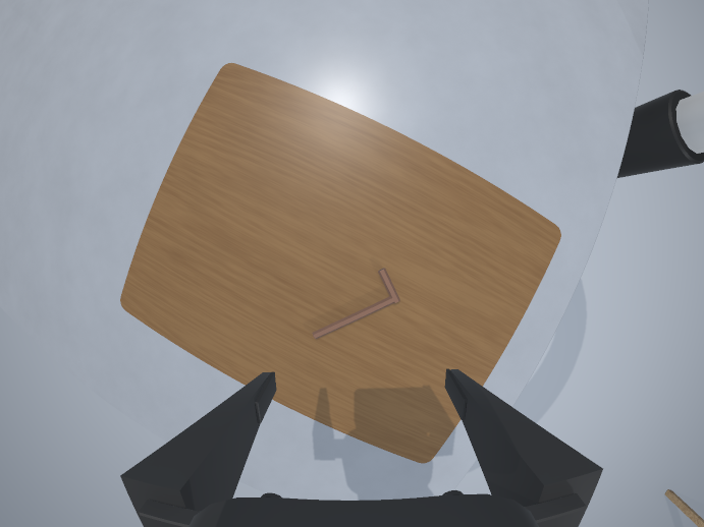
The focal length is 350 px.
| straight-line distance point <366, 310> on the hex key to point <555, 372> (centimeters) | 97 |
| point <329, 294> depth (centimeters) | 29 |
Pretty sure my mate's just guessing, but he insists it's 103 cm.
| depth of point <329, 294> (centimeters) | 29 |
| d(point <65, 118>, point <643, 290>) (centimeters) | 150 |
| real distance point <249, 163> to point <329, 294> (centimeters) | 13 |
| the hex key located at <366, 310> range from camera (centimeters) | 29 |
